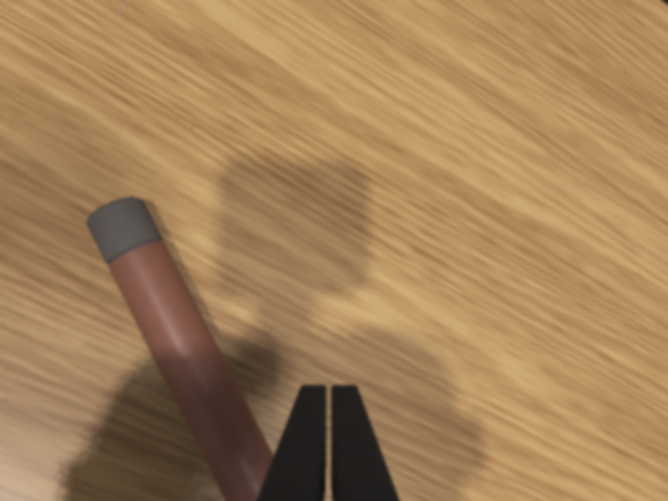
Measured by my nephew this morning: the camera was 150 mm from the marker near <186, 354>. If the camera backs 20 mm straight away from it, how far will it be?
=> Going by the figure you gave, it's 170 mm.
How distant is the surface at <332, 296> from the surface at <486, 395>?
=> Straight line: 67 mm.
